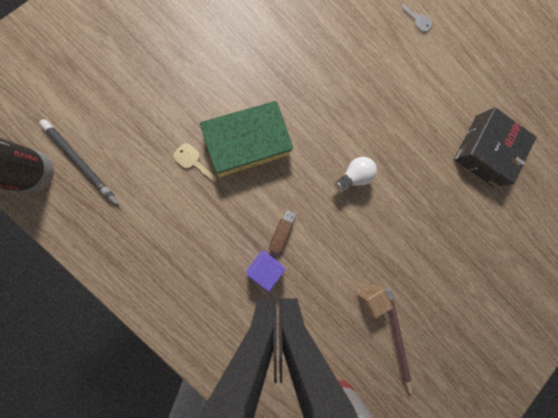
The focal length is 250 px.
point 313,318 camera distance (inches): 13
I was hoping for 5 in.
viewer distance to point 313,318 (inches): 13
